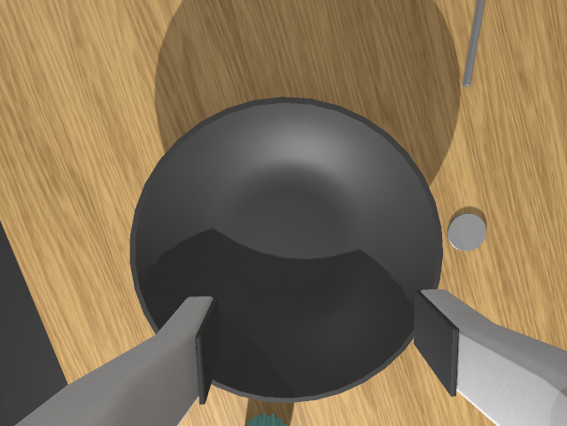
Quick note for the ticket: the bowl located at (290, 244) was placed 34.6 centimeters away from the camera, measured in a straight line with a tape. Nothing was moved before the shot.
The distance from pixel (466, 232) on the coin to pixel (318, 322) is 15.6 centimeters.
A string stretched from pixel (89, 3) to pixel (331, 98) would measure 21.6 centimeters.
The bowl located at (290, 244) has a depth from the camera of 34.6 centimeters.
